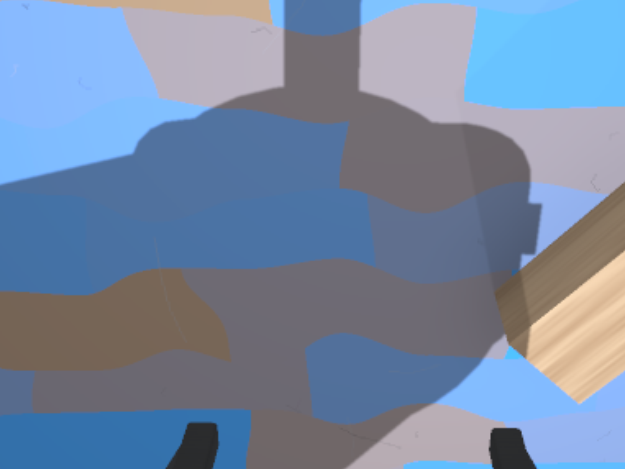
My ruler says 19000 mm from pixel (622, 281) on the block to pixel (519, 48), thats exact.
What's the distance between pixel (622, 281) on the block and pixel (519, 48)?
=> Roughly 95 mm. The 19000 mm figure must have the wrong number or unit.
